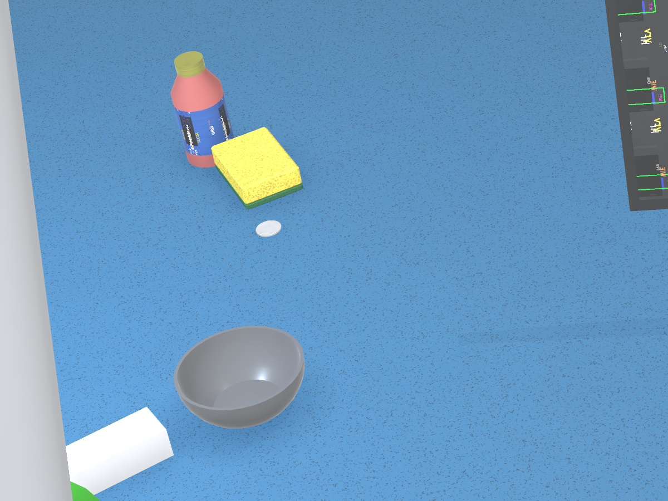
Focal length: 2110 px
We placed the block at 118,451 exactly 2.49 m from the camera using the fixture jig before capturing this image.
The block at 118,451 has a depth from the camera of 2.49 m.
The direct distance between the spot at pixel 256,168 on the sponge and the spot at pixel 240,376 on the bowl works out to 0.43 m.
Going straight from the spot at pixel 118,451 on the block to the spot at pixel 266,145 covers 0.66 m.
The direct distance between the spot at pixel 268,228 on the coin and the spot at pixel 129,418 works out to 0.45 m.
